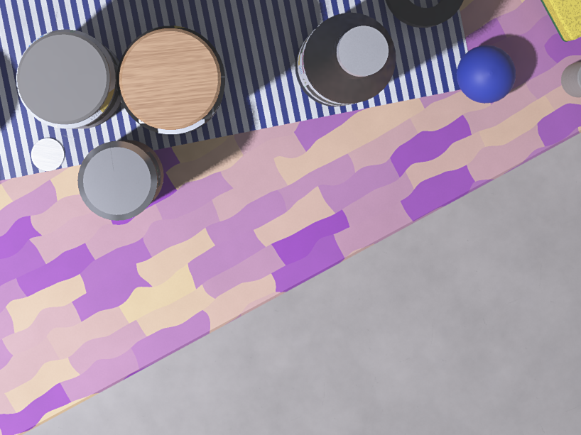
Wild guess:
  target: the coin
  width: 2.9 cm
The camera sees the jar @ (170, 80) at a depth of 104.9 cm.
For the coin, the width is 2.4 cm.
